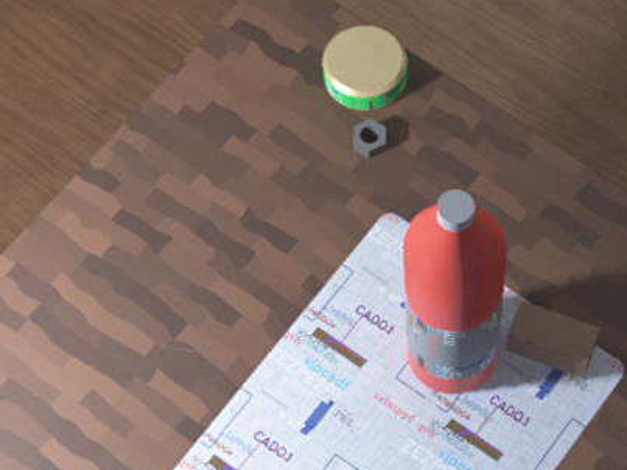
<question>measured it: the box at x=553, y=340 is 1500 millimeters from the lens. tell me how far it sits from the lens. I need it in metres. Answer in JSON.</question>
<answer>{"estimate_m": 1.5}</answer>
